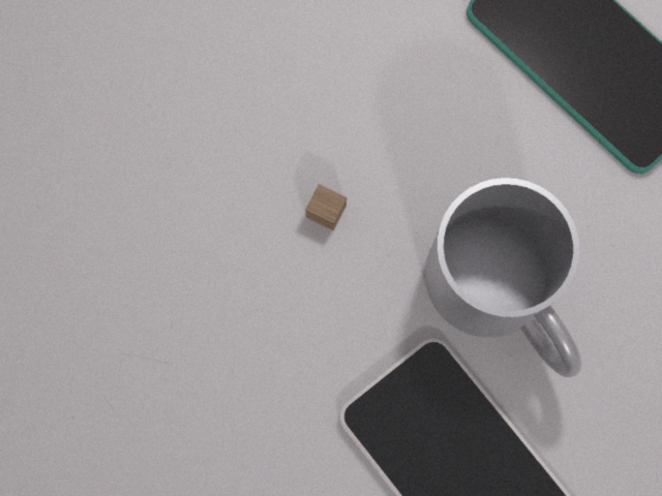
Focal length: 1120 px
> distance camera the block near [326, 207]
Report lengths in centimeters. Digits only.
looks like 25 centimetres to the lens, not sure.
62.8
